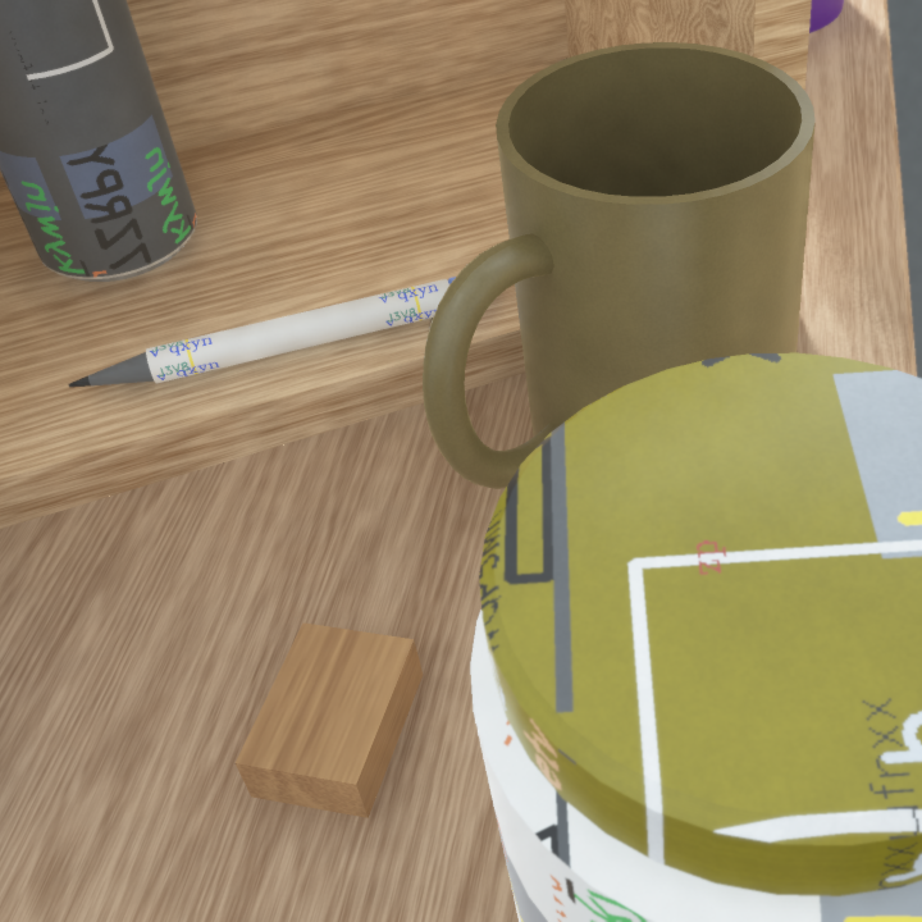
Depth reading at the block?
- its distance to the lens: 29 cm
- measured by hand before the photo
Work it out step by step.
Depth = 29.0 cm (from the question)
No estimate is needed, so the answer is 29.0 cm.
